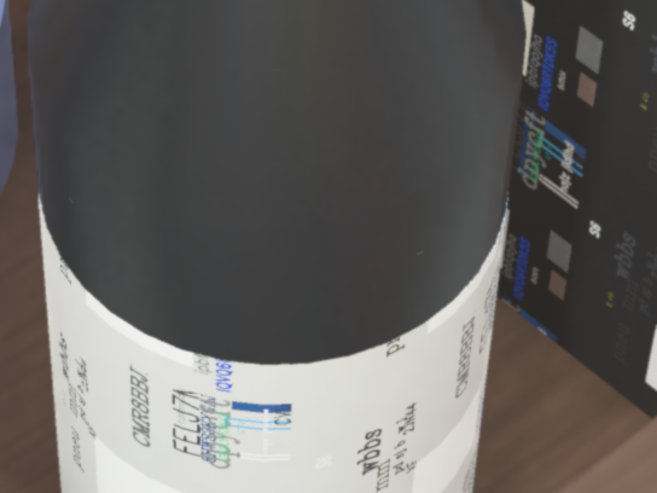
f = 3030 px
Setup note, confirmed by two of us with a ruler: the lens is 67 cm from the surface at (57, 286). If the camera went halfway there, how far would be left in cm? That comes to 33.5 cm.
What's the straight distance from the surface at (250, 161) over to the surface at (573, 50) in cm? 22.2 cm
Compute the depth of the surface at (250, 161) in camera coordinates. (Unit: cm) The depth is 59.4 cm.
